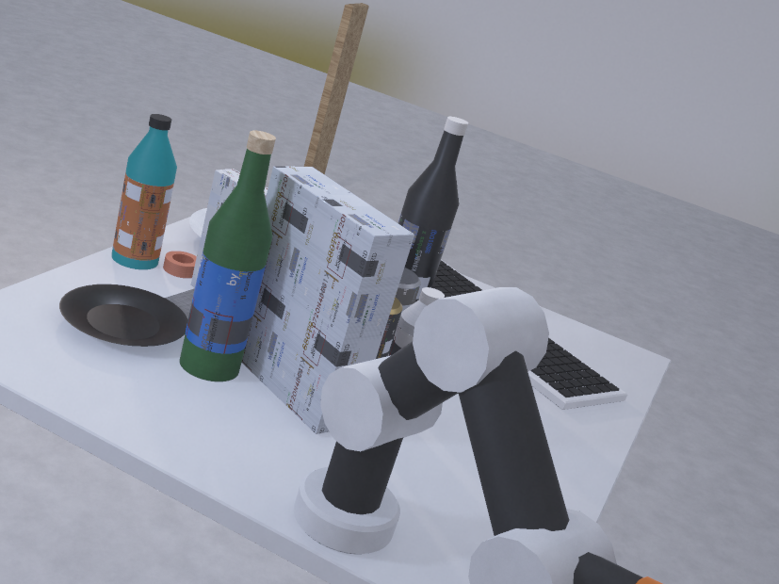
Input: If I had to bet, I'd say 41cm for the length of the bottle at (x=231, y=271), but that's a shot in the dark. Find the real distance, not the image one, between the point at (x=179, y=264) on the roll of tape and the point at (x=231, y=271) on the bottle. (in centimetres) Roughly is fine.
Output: Looks like 32cm.
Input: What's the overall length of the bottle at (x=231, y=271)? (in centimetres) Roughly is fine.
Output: It's 31cm long.
